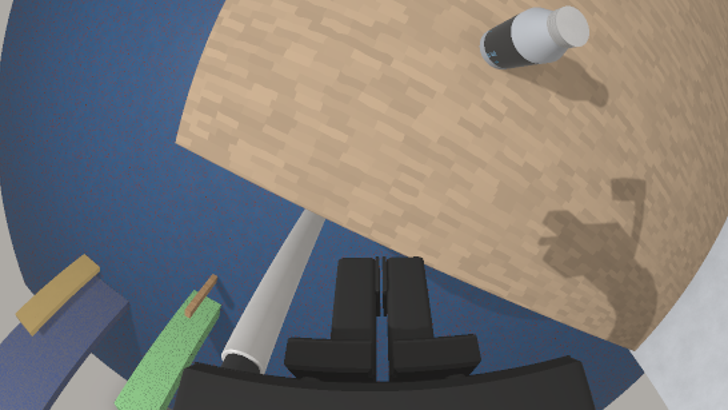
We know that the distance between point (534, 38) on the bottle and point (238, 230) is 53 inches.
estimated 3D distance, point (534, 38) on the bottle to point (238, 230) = 53 inches
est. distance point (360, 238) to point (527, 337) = 49.3 inches
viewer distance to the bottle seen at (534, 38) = 5.6 inches
